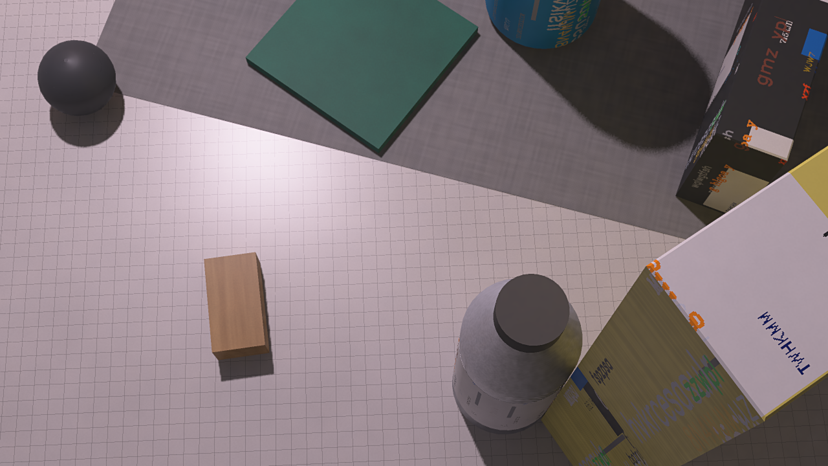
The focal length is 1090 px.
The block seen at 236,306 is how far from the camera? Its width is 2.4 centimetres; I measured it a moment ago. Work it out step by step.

True size ≈ 2.4 cm (from the question)
Edge pixels: (208, 308), (264, 303)
Size in pixels = √((264 − 208)² + (308 − 303)²) = 56 px
Depth = focal length × true size ÷ size in pixels = 1090 × 2.4 ÷ 56 = 46.7 cm
